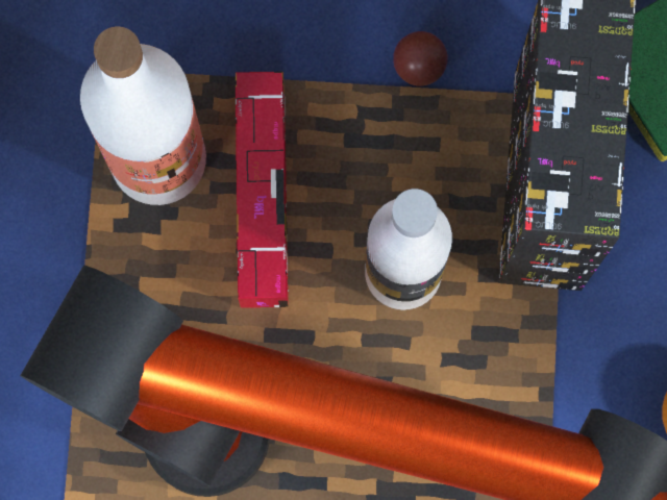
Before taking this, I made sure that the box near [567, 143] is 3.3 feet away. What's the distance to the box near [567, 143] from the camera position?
3.3 feet
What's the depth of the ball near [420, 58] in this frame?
Roughly 3.8 feet
